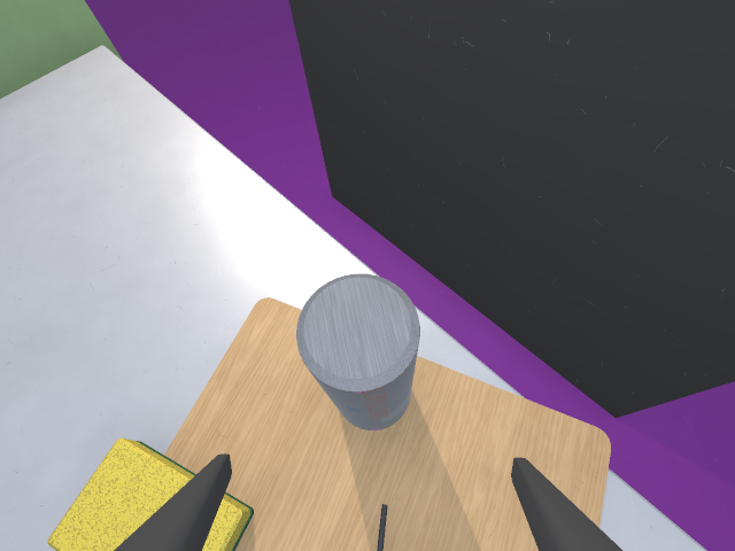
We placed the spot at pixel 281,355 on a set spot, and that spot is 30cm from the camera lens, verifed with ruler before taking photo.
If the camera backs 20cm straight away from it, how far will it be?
50cm.
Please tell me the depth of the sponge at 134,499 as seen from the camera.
23.8cm.
